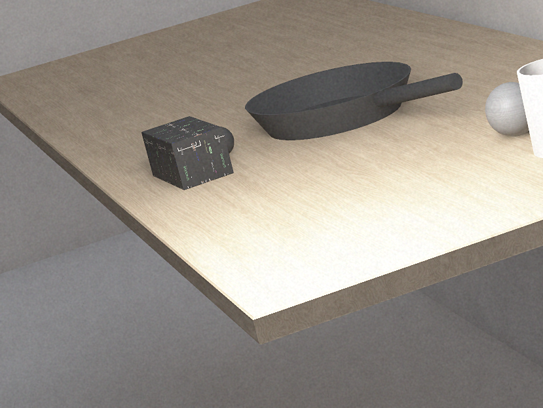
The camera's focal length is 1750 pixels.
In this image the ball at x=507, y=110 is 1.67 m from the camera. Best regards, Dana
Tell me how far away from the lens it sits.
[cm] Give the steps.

Depth ≈ 167.0 cm (as stated)
Answer: 167.0 cm
